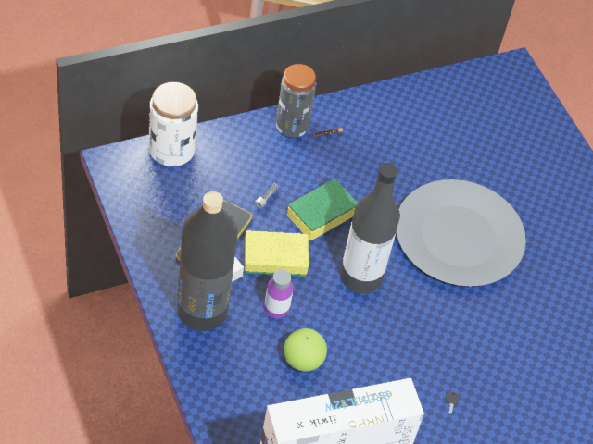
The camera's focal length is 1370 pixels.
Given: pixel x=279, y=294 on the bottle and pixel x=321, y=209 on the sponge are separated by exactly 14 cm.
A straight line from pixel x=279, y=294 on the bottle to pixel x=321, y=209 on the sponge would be 14 cm long.
